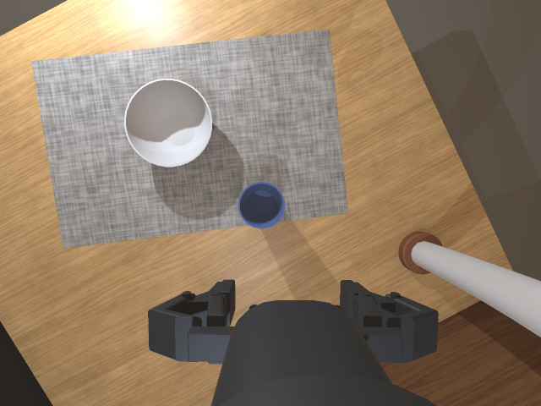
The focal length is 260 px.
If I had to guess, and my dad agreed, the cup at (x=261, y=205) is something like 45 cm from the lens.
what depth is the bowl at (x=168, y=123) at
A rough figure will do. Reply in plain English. I'd say 53 cm.
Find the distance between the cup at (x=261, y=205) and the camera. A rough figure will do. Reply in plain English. Maybe 55 cm.
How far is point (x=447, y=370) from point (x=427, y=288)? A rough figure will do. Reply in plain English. About 16 cm, straight-line.
